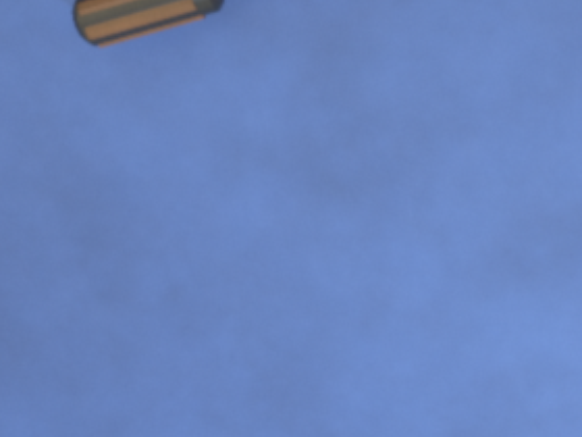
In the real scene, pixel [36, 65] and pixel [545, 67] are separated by 24 cm, point to point.
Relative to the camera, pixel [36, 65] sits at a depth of 45 cm.
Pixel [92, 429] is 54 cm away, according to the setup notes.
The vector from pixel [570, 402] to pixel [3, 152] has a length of 32 cm.
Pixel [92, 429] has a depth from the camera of 54 cm.
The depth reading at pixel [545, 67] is 43 cm.
